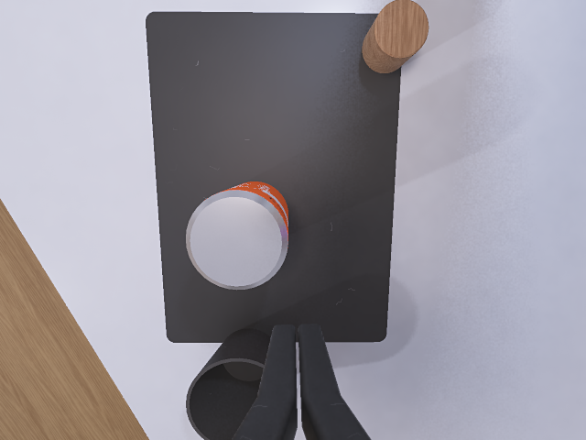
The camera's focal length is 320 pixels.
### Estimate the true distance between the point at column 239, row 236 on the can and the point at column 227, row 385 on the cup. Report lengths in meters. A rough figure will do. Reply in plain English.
The Euclidean distance from the point at column 239, row 236 on the can to the point at column 227, row 385 on the cup measures 0.21 m.

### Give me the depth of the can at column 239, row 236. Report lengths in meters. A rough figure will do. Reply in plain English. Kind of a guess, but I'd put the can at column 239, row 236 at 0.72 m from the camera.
The camera sees the can at column 239, row 236 at a depth of 0.2 m.

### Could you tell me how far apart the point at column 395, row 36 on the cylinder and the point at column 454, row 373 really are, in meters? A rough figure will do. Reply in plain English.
The Euclidean distance from the point at column 395, row 36 on the cylinder to the point at column 454, row 373 measures 0.35 m.

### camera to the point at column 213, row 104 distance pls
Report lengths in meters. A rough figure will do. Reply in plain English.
The camera is separated from the point at column 213, row 104 by 0.31 m.

